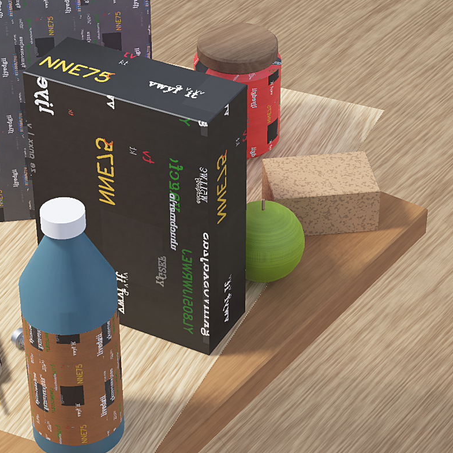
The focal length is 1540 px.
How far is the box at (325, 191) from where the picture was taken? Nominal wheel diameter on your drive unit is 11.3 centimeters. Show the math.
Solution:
Physical span ~ 7.3 cm
Edge pixels: (318, 155), (324, 234)
Span in pixels = sqrt((324 - 318)**2 + (234 - 155)**2) = 79 px
Depth = focal length * physical span / span in pixels = 1540 * 7.3 / 79 = 142.3 cm
